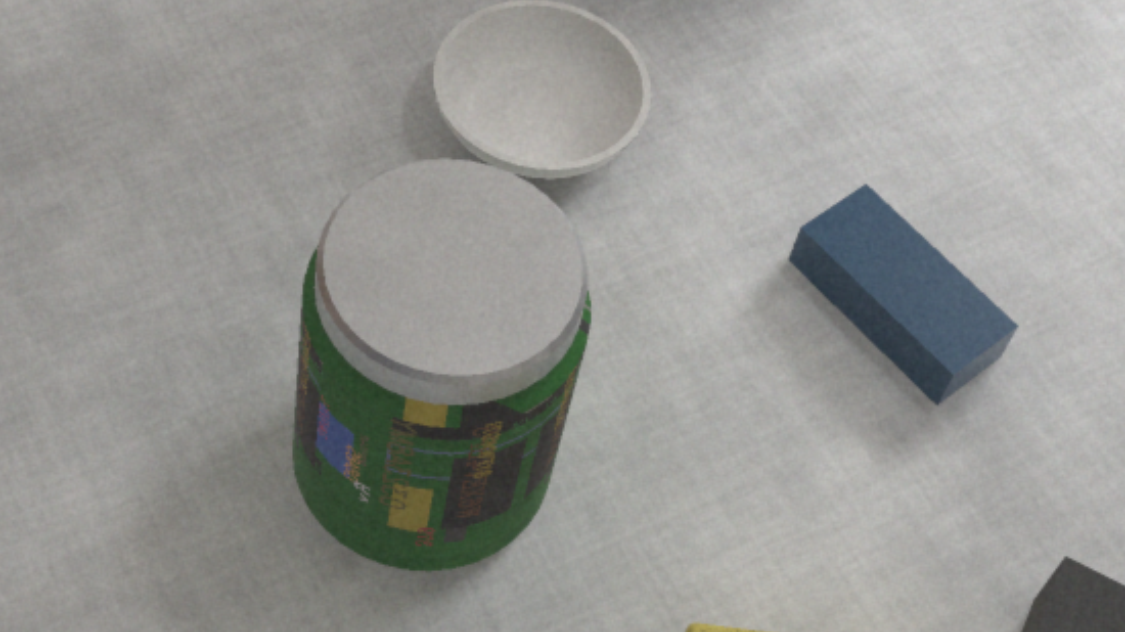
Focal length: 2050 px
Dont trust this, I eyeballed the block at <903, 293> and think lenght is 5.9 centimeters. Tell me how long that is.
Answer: 8.1 centimeters
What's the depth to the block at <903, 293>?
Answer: 73.8 centimeters
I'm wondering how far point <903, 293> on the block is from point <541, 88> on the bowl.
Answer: 16.2 centimeters
